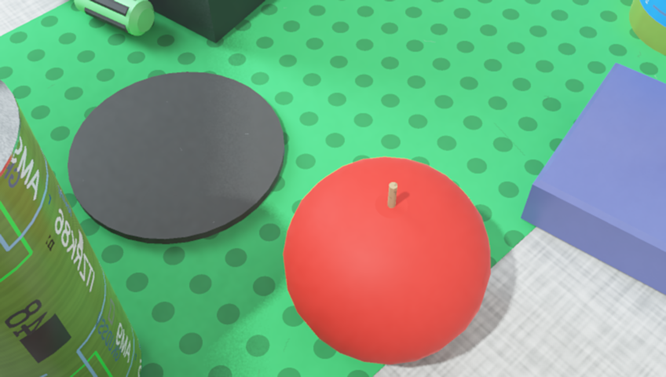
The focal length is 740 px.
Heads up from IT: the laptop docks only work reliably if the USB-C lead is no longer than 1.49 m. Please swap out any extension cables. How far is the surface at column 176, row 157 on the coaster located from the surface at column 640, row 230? Close to 0.19 m.
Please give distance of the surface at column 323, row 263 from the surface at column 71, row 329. 0.08 m or so.
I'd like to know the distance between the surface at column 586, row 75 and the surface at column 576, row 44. The distance is about 0.02 m.
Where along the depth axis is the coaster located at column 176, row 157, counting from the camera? I'd say 0.32 m.
